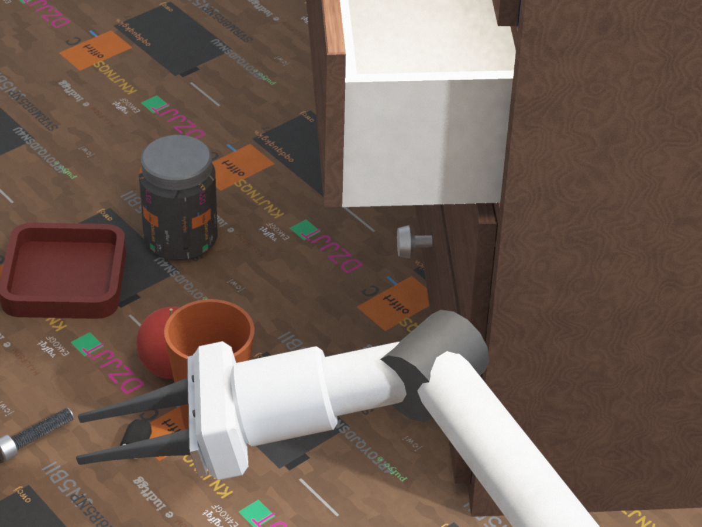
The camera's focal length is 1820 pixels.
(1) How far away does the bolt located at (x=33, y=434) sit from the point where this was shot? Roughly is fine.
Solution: 5 feet
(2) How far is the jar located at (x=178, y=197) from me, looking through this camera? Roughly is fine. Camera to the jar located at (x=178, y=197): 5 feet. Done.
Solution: 5 feet
